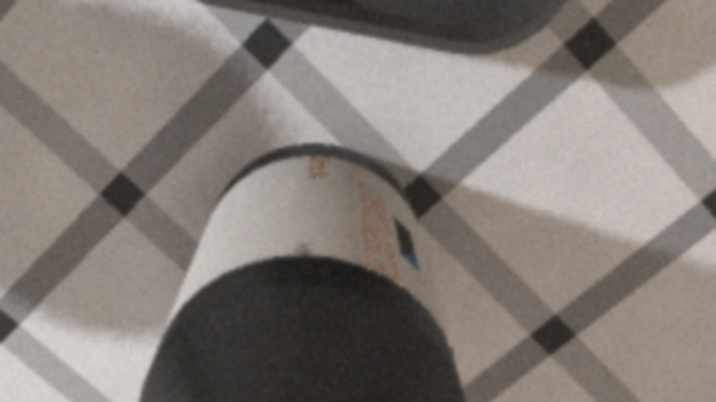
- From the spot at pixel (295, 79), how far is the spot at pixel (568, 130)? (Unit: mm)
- 75 millimeters
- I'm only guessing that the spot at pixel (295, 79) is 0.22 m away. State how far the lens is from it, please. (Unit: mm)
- 240 millimeters
